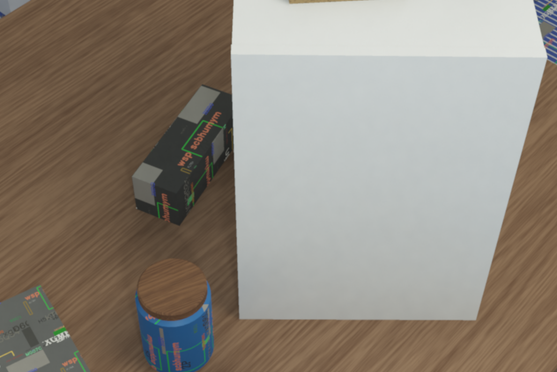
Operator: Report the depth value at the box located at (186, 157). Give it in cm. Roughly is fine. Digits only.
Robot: 146
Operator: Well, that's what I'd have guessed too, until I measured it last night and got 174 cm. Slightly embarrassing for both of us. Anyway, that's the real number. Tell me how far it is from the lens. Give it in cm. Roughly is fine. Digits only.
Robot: 174
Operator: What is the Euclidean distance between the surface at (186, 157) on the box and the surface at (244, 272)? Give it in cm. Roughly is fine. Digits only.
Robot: 28
